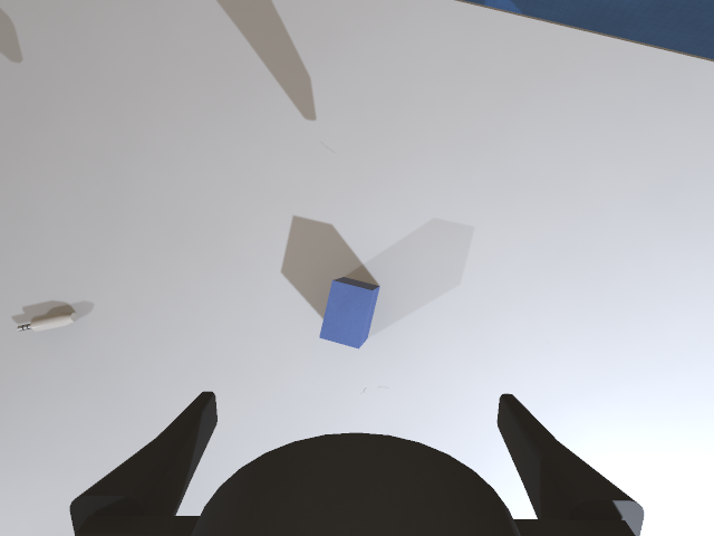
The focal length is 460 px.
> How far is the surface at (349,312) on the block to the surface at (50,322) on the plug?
19.9cm
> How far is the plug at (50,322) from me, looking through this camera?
29.5cm
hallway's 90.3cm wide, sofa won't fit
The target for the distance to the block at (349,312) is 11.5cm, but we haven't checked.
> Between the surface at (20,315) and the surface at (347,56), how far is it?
26.9cm
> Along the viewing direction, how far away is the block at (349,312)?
23.9cm
